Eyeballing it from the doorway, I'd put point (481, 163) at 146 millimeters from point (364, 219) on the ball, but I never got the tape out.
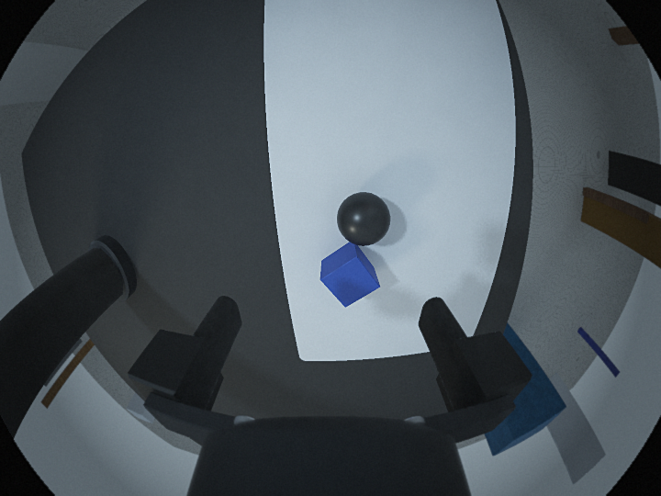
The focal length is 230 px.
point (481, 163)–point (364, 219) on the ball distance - 128 millimeters
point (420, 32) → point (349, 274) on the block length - 212 millimeters
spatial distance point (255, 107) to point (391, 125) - 107 millimeters
